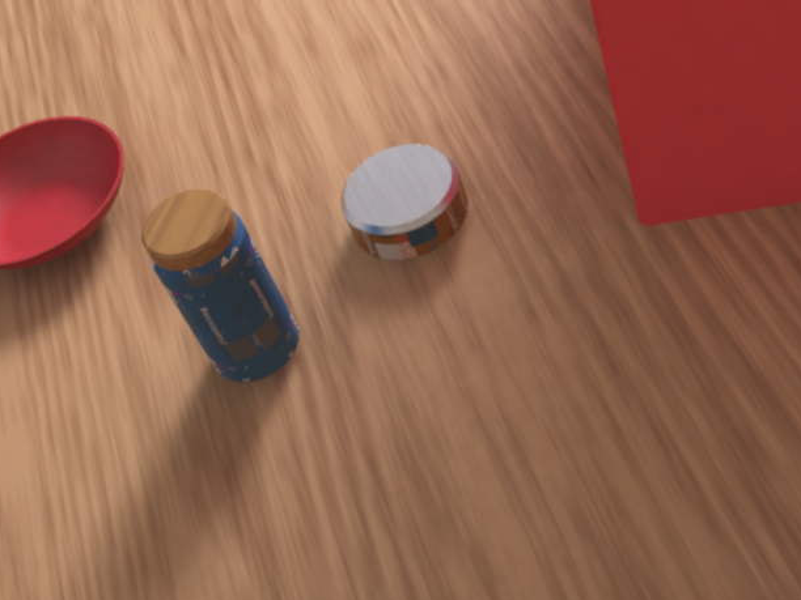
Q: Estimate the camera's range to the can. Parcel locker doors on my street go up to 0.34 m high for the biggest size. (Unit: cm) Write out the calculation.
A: True size ≈ 8.2 cm
Endpoints: (348, 222), (461, 182)
Apparent size = sqrt((461 - 348)^2 + (222 - 182)^2) = 120 px
Focal length ≈ 1440 px
Distance = focal length * true size / apparent size = 1440 * 8.2 / 120 = 98.4 cm
